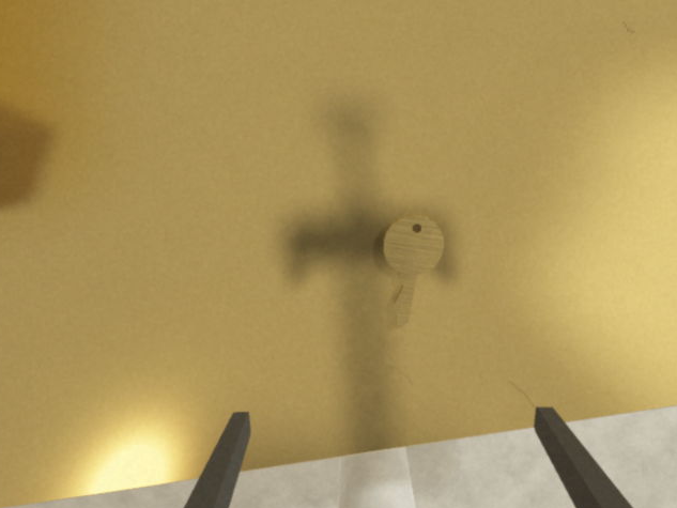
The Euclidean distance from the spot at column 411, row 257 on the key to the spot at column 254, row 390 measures 0.098 meters.
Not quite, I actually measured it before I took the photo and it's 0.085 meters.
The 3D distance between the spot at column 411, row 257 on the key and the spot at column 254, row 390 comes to 0.085 meters.
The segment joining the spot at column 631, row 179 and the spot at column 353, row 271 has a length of 0.108 meters.
